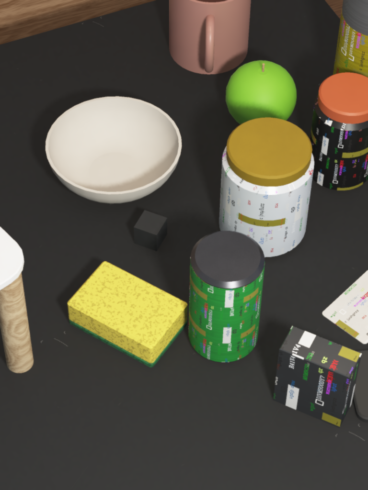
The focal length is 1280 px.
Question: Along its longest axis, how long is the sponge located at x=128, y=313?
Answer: 10.2cm

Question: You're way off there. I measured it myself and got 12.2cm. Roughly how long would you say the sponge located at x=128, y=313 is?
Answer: 12.2cm

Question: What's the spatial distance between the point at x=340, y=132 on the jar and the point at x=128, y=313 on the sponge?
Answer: 33.8cm

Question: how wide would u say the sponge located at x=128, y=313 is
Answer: 8.3cm

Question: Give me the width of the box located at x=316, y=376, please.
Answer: 8.8cm

